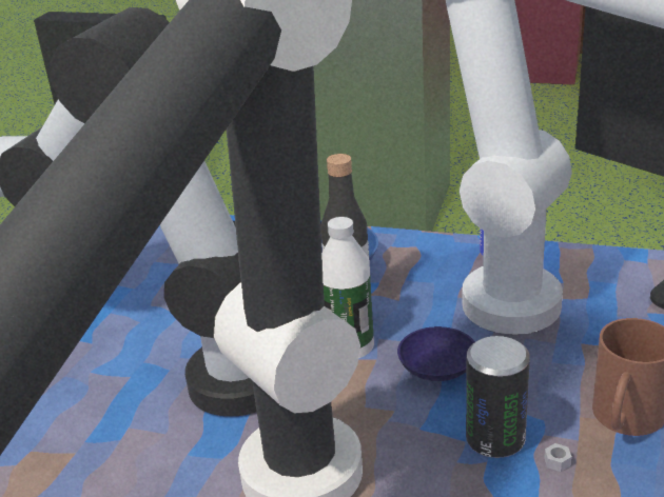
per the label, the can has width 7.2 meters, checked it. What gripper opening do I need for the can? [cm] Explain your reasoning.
7.2 meters can't be right, so I'll go by the picture.
Distance from the camera ≈ 94.3 cm
Edges: (466, 395), (527, 397)
Apparent size = sqrt((527 - 466)^2 + (397 - 395)^2) = 61 px
Focal length ≈ 890 px
Physical size = distance from the camera * apparent size / focal length = 94.3 * 61 / 890 = 6.5 cm
